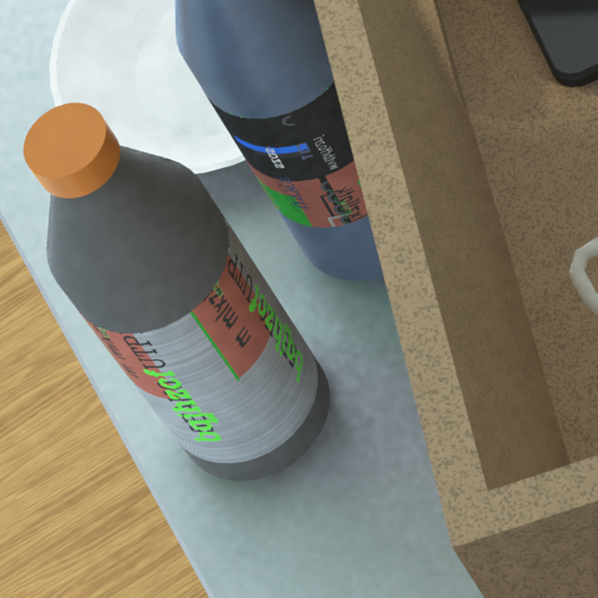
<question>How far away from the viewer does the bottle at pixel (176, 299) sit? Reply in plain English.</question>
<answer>Maybe 974 millimetres.</answer>
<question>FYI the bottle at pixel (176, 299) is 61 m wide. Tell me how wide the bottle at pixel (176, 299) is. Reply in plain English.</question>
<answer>That 61 m doesn't fit this picture. I'd estimate 61 millimetres.</answer>
